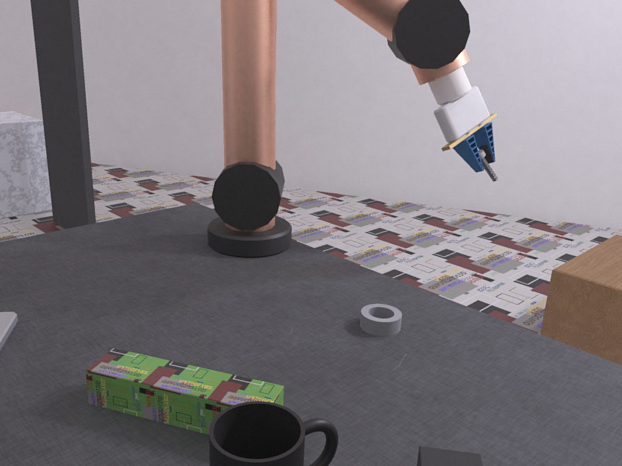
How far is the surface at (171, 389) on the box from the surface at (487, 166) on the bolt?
641 millimetres
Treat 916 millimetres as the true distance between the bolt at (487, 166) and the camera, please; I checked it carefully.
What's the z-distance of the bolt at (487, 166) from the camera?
916 millimetres
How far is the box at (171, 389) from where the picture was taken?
506 millimetres
